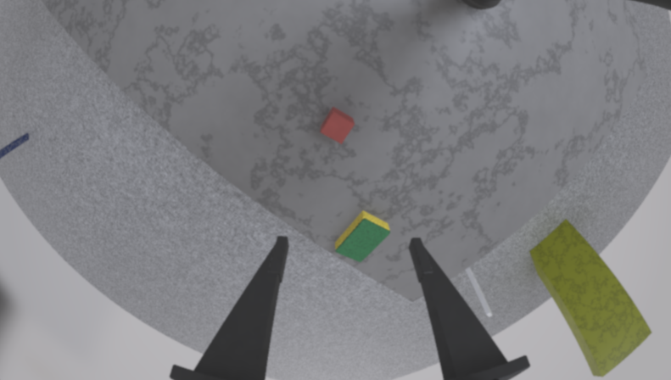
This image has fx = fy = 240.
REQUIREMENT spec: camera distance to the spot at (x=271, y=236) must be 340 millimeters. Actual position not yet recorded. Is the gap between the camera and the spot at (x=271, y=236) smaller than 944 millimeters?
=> No
